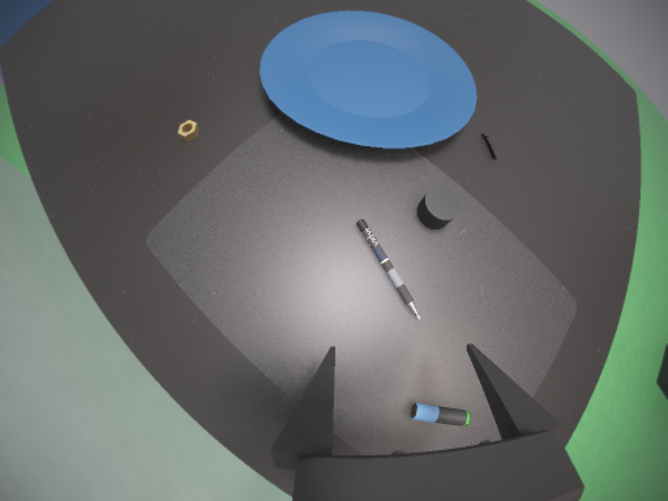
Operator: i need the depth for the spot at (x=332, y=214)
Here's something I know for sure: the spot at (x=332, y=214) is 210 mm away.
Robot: That's 210 mm.
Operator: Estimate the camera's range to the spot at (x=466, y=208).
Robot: The depth is 218 mm.
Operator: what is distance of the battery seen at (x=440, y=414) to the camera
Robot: 164 mm from the camera.
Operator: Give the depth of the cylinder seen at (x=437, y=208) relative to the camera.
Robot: The depth is 195 mm.
